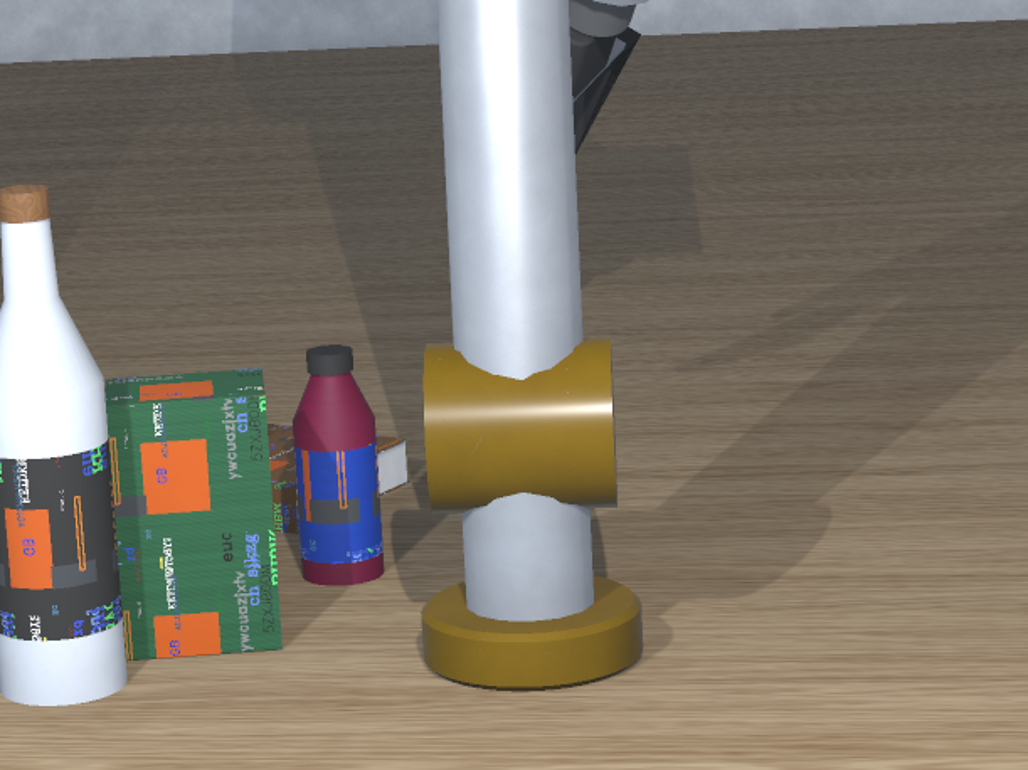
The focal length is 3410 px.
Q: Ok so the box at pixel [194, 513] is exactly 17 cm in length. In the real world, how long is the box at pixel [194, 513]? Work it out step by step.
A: Physical size ≈ 17.0 cm, as given
So the length is 17.0 cm.
